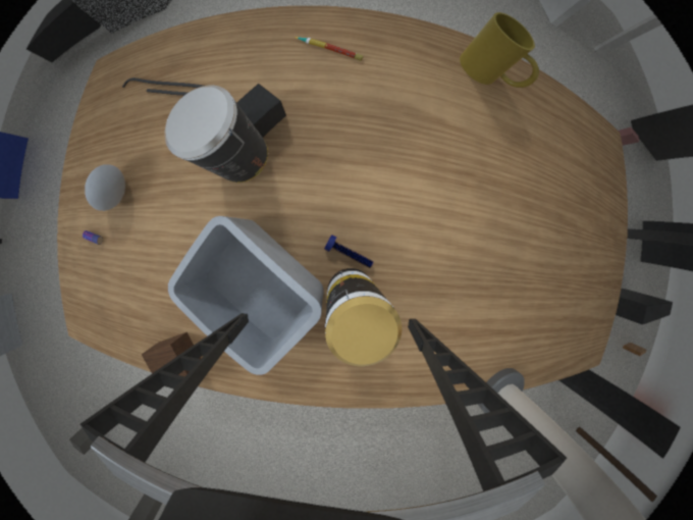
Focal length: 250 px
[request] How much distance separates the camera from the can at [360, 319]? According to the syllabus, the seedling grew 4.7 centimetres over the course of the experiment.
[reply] 15.9 centimetres
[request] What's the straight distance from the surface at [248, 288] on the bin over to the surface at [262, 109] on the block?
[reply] 20.6 centimetres
